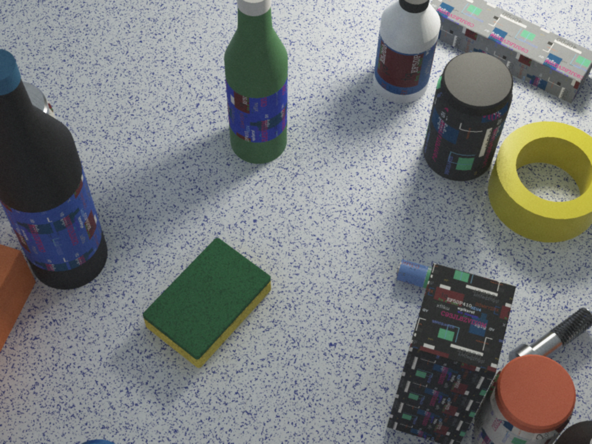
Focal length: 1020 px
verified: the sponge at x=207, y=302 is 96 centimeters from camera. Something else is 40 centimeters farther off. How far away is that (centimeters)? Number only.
136
